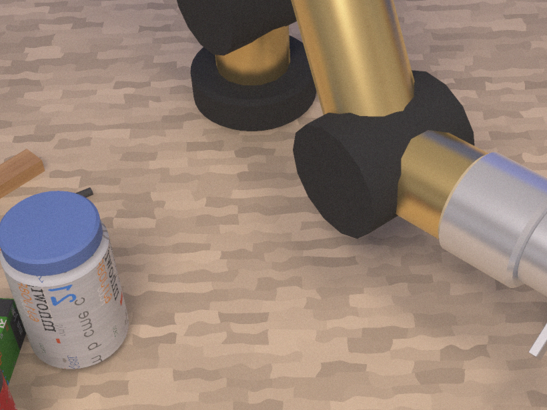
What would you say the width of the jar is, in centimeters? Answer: 6.7 centimeters.
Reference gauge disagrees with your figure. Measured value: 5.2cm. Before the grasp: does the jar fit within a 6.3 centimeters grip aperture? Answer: Yep.
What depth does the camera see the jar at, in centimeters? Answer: 47.5 centimeters.
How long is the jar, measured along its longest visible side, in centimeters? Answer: 9.6 centimeters.
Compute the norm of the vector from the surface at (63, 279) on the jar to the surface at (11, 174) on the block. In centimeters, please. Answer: 17.3 centimeters.
